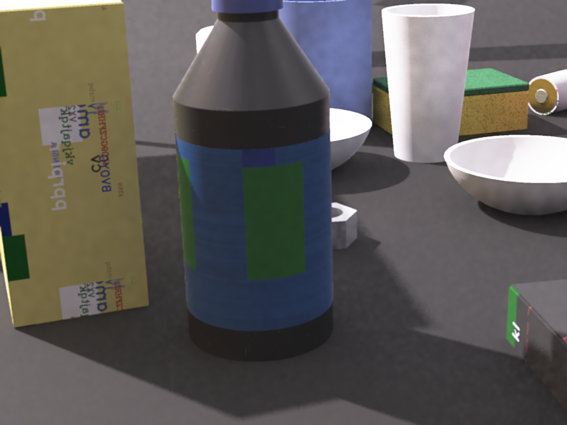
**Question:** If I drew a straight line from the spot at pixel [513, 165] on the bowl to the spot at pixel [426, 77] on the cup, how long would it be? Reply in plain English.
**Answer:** From the spot at pixel [513, 165] on the bowl to the spot at pixel [426, 77] on the cup it is 8.8 centimeters.

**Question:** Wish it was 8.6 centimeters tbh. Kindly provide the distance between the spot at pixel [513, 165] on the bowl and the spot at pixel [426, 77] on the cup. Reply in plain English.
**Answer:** From the spot at pixel [513, 165] on the bowl to the spot at pixel [426, 77] on the cup it is 8.8 centimeters.

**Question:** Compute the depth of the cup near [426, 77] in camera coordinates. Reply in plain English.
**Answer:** The distance from the camera to the cup near [426, 77] is 67.7 centimeters.

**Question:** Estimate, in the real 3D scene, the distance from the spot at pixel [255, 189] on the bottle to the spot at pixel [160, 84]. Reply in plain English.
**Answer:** The Euclidean distance from the spot at pixel [255, 189] on the bottle to the spot at pixel [160, 84] measures 62.9 centimeters.

